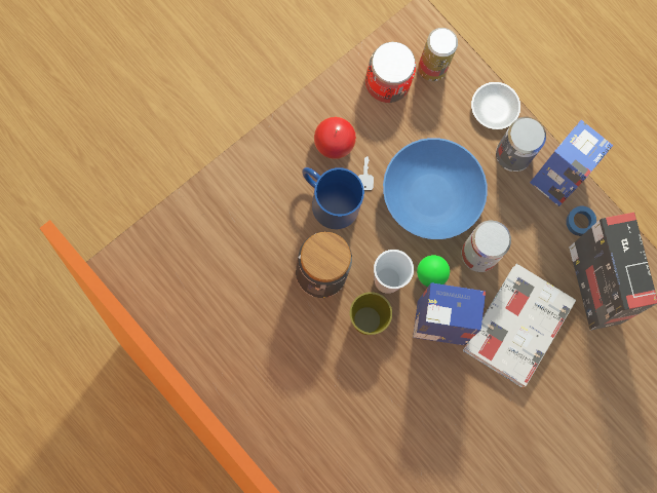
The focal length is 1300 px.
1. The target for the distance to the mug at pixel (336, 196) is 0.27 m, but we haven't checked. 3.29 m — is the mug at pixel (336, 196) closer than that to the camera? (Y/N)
Y
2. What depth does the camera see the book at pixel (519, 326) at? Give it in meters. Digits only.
2.24
